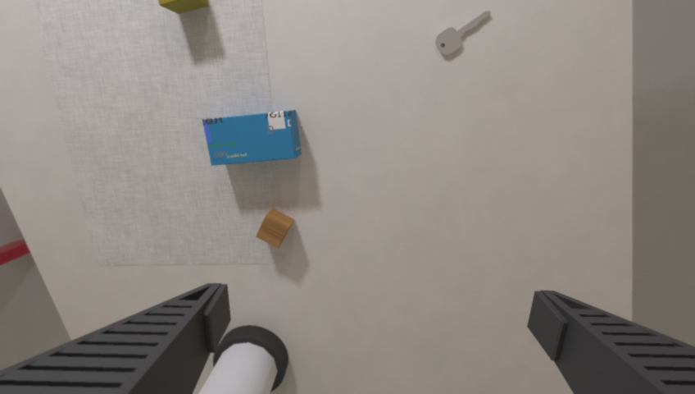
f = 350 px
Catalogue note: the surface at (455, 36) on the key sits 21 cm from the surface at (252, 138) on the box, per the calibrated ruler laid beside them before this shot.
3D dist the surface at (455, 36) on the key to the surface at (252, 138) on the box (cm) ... 21
